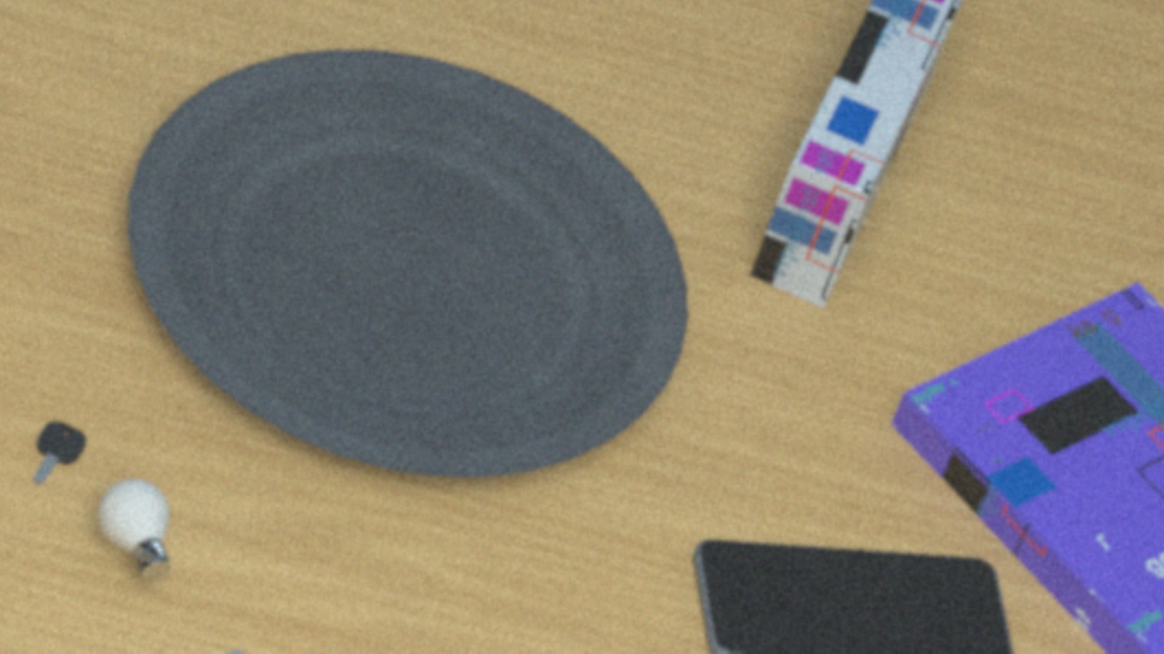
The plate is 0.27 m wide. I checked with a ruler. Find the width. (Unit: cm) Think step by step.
True span ≈ 27.0 cm (from the question)
Answer: 27.0 cm
